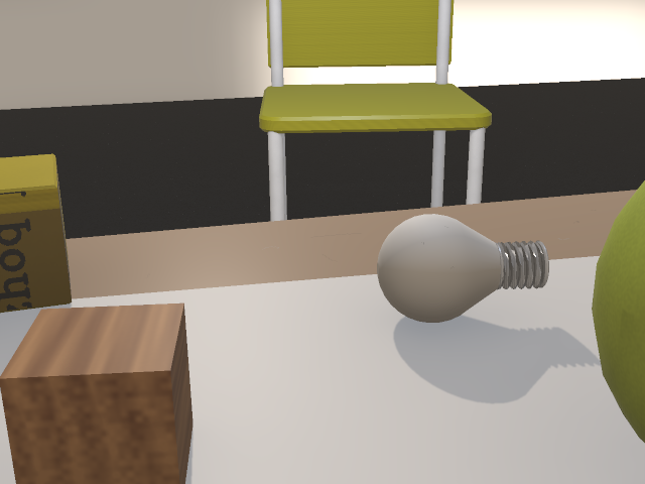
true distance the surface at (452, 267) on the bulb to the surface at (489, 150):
3.097 m
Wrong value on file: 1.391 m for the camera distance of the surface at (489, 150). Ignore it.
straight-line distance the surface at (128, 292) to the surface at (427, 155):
2.953 m
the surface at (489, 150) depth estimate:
3.217 m
